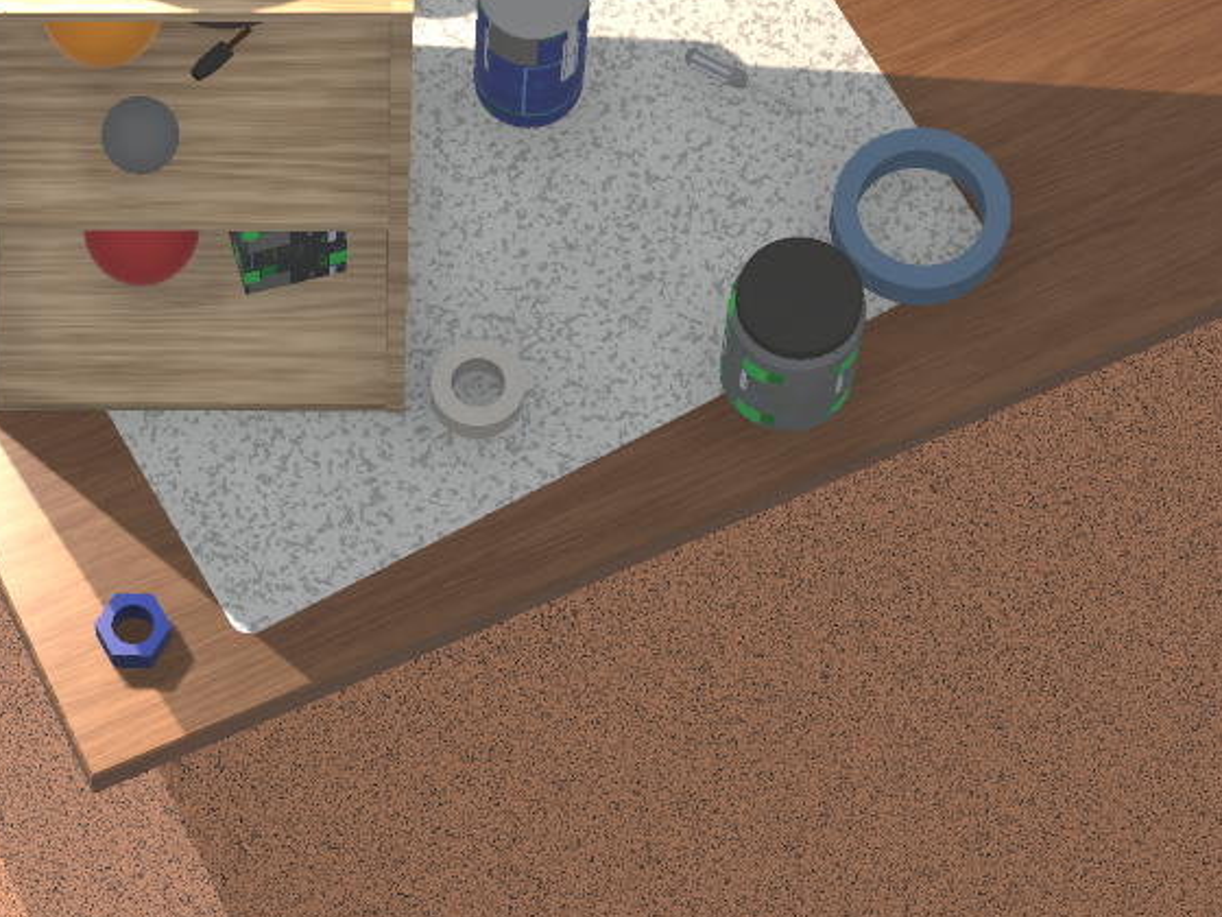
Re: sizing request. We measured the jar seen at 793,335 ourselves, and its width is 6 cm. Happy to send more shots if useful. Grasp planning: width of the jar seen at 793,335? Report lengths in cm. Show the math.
True size = 6.0 cm (your figure)
There's nothing to calculate: the width is 6.0 cm.
